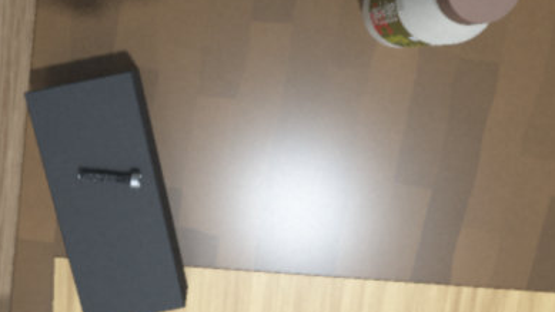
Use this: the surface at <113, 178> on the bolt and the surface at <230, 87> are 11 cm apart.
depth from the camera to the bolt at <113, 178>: 38 cm
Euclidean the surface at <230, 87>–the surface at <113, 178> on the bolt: 11 cm
